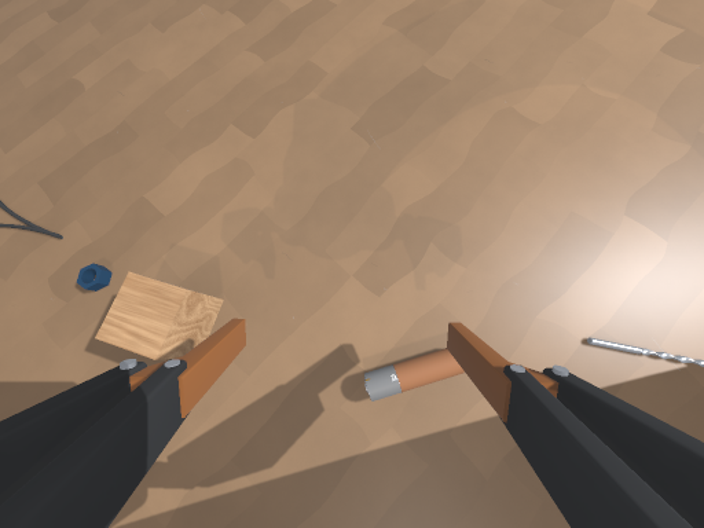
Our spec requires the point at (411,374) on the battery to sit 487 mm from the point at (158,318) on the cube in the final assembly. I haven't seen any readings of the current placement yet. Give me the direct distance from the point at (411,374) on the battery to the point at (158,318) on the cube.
167 mm or so.
